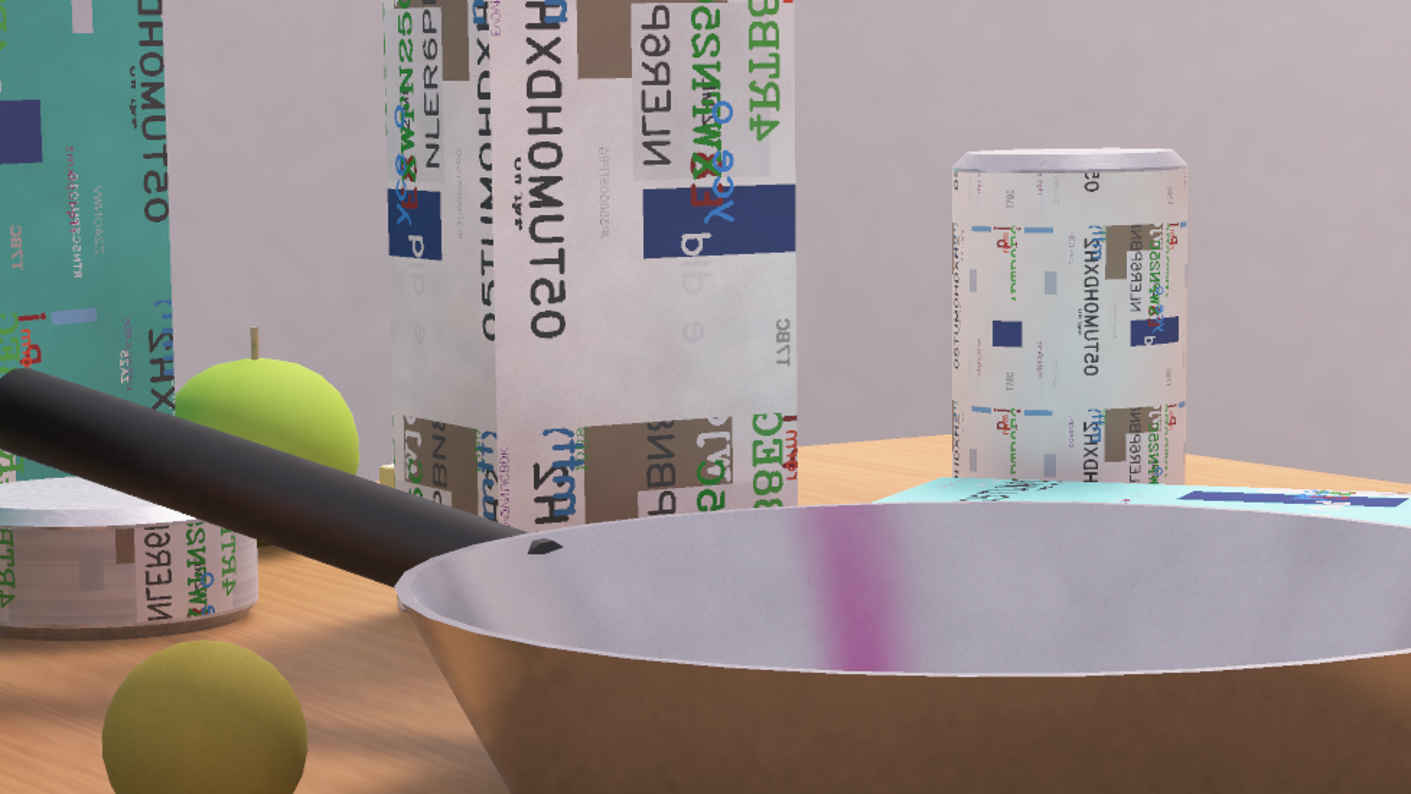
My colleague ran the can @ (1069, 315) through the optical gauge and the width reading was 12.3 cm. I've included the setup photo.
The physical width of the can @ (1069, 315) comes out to 12.3 cm.
